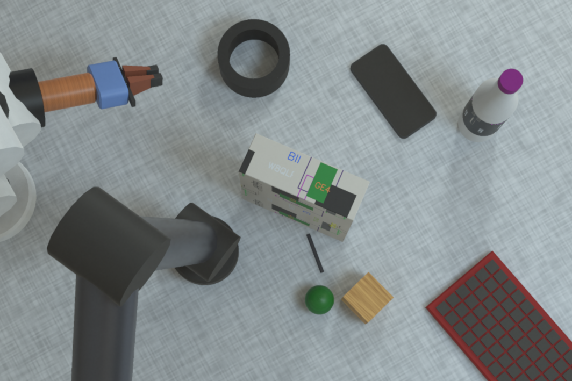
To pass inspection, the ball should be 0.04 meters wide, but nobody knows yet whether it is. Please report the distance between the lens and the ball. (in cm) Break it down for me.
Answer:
Actual span: about 4.2 cm
Edge pixels: (305, 299), (334, 299)
Apparent span = 334 - 305 = 29 px
Focal length: about 1050 px
Distance = focal length * actual span / apparent span = 1050 * 4.2 / 29 = 152.1 cm
